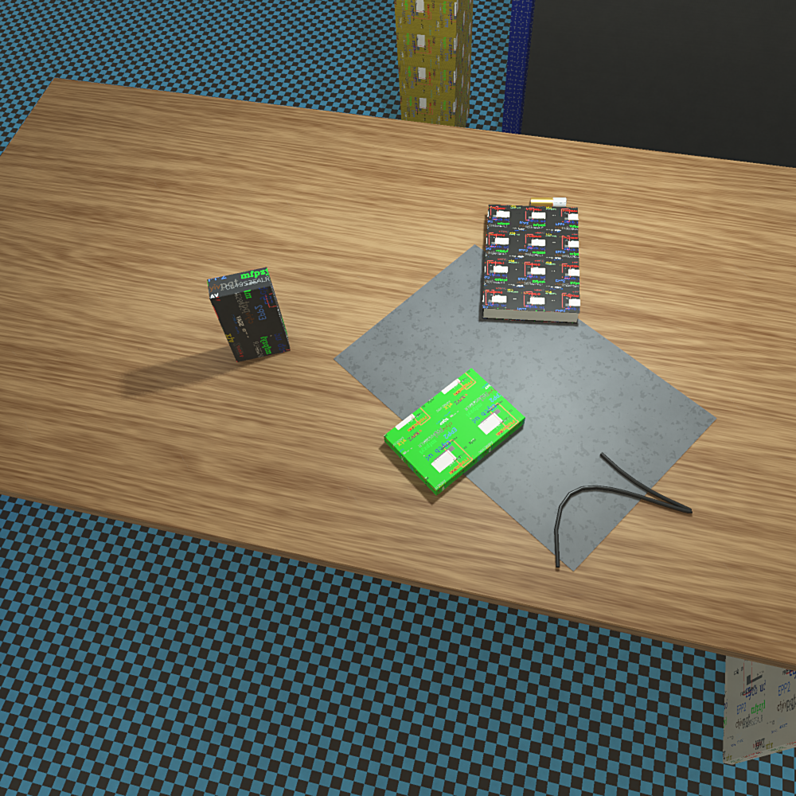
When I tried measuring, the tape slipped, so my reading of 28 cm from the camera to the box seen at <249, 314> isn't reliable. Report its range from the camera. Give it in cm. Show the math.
Physical size ≈ 9.5 cm
Edge pixels: (220, 323), (278, 306)
Apparent size = √((278 − 220)² + (323 − 306)²) = 60 px
Focal length ≈ 770 px
Depth = focal length × physical size ÷ apparent size = 770 × 9.5 ÷ 60 = 121.9 cm
